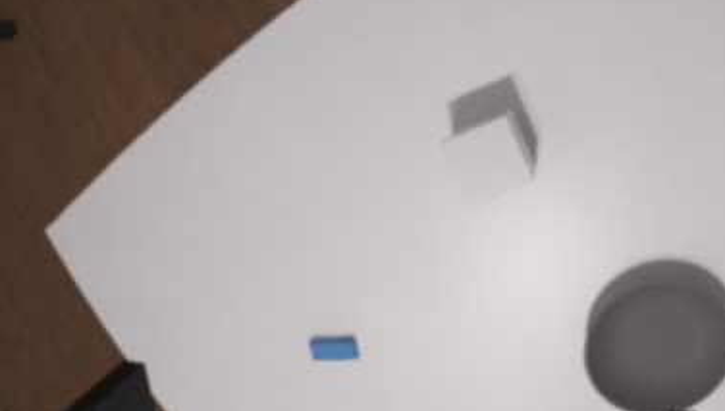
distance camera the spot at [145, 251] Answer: 21.6 inches
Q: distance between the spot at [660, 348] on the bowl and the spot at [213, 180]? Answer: 14.6 inches
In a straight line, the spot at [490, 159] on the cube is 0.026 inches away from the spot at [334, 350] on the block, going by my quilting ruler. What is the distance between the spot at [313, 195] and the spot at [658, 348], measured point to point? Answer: 11.2 inches
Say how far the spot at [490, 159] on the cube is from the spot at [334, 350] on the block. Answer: That 0.026 inches doesn't fit this picture. I'd estimate 8.3 inches.
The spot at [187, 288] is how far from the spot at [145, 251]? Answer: 2 inches
